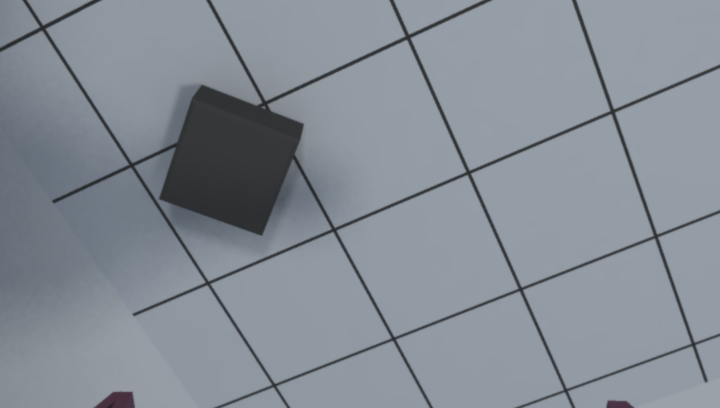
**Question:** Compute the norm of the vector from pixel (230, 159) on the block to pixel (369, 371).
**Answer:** 111 mm

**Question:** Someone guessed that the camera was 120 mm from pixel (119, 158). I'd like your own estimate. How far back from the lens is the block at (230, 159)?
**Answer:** 240 mm

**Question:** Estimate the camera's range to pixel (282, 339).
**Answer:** 292 mm

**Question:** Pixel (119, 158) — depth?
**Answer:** 260 mm

